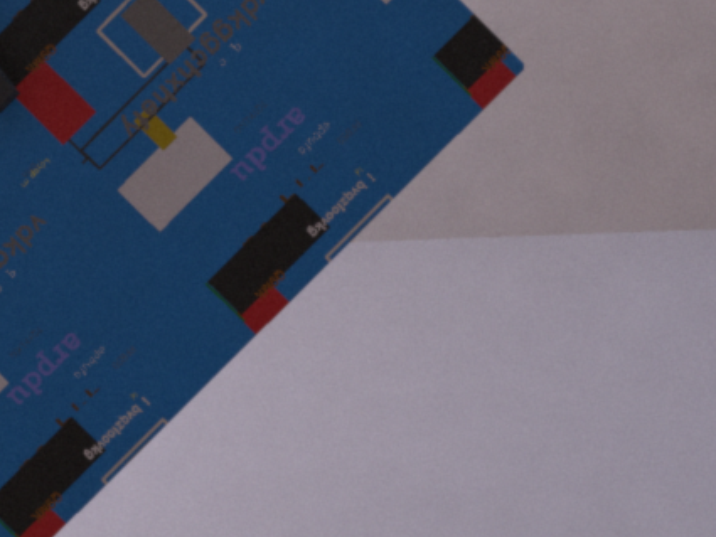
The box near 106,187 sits 0.57 metres from the camera.
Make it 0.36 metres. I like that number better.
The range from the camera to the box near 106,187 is 0.57 metres.
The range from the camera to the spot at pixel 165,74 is 0.57 metres.
